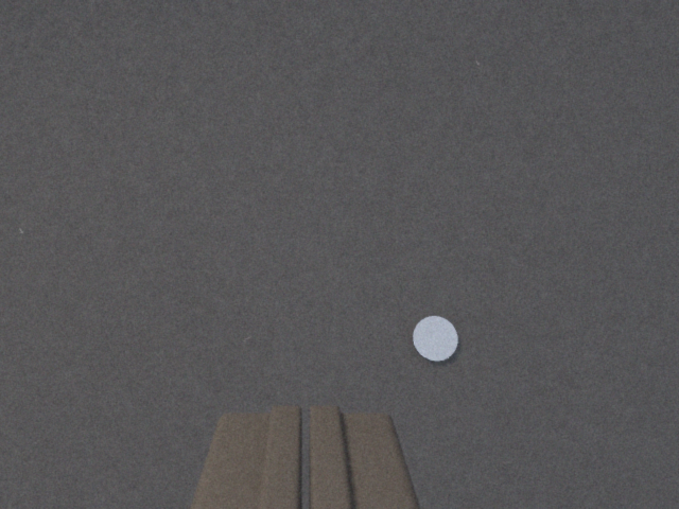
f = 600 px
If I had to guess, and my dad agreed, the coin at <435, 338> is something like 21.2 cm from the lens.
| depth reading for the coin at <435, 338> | 26.5 cm |
